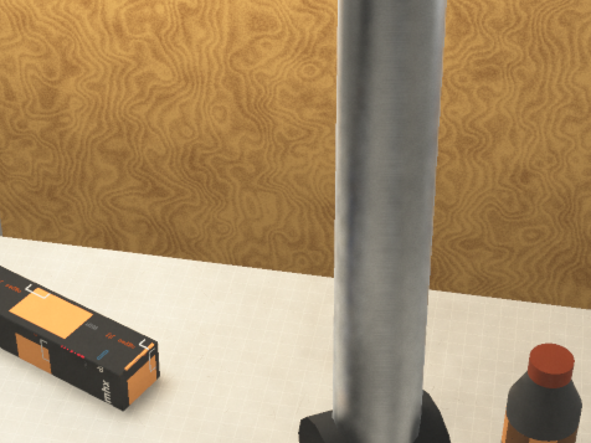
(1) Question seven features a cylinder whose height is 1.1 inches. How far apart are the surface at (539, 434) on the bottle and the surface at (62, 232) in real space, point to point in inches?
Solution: approximately 25.4 inches
